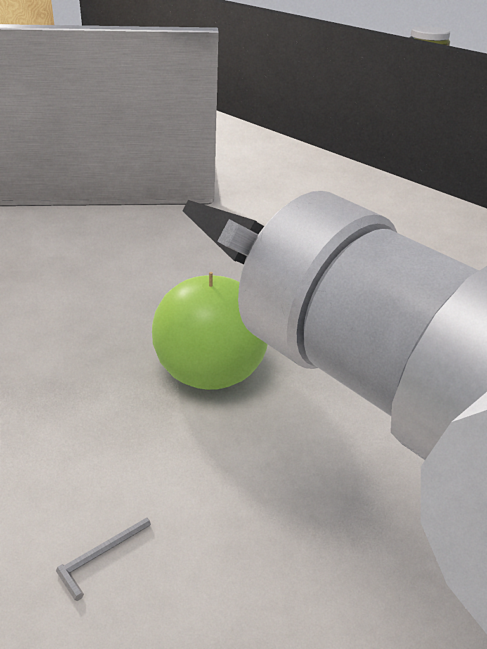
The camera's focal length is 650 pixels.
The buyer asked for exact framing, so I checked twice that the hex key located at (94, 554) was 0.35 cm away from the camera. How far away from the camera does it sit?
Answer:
0.35 cm can't be right. It looks like about 0.346 m.
